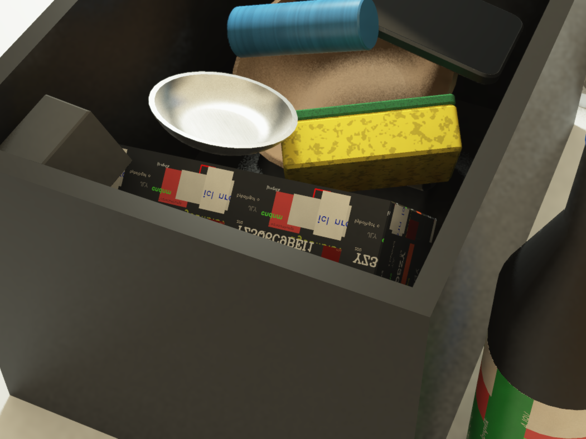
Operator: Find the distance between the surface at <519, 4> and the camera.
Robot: 0.792 m
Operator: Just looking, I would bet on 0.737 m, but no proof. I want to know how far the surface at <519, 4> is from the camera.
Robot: 0.792 m
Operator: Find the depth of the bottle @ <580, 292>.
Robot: 0.48 m
